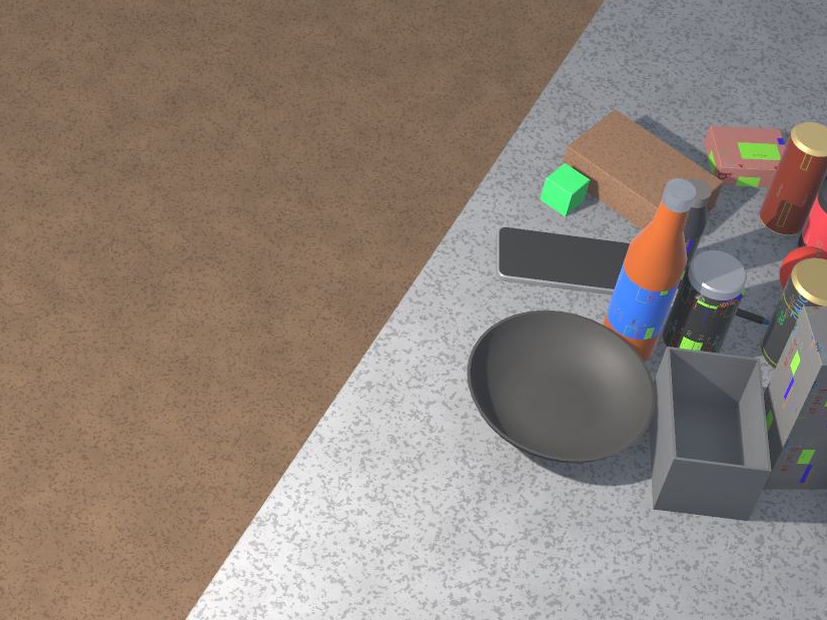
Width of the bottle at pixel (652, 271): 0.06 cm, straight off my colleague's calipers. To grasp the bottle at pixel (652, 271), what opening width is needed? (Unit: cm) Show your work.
0.06 cm can't be right, so I'll go by the picture.
Distance from the camera ~ 196.5 cm
Edge pixels: (626, 256), (681, 276)
Span in the image = sqrt((681 - 626)**2 + (276 - 256)**2) = 59 px
Focal length ~ 1980 px
Actual span = distance from the camera * span in the image / focal length = 196.5 * 59 / 1980 = 5.9 cm
